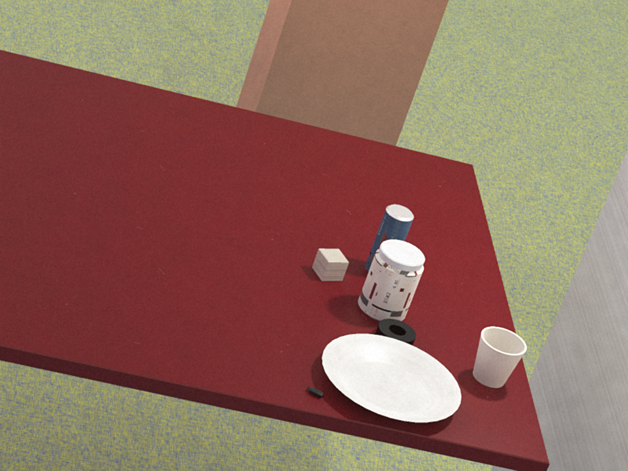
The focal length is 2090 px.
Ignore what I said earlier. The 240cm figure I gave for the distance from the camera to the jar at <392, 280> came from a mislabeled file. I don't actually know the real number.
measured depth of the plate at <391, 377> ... 356cm
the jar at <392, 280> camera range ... 367cm
